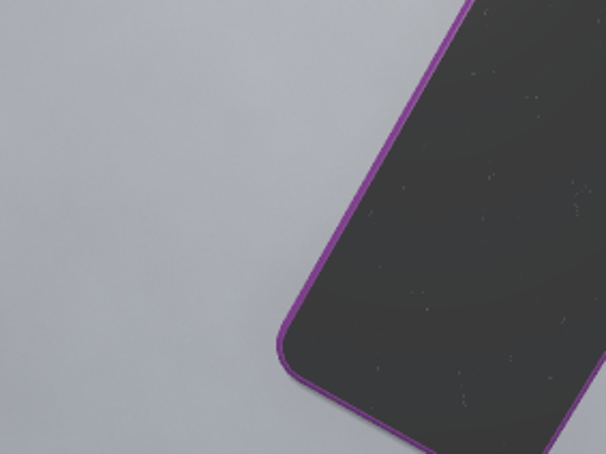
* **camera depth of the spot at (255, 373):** 0.178m.
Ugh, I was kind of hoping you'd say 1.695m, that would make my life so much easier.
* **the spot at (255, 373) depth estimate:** 0.178m.
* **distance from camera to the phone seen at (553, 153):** 0.153m.
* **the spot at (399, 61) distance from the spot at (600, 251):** 0.072m.
